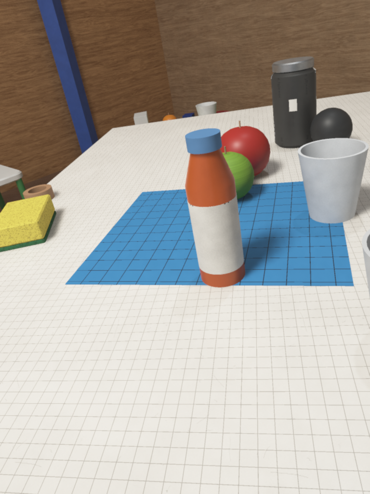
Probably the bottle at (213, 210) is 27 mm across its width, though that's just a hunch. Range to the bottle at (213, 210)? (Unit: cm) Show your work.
Real span ≈ 4.3 cm
Endpoints: (189, 212), (237, 204)
Apparent span = √((237 − 189)² + (212 − 204)²) = 49 px
Focal length ≈ 410 px
Depth = focal length × real span ÷ apparent span = 410 × 4.3 ÷ 49 = 36.0 cm
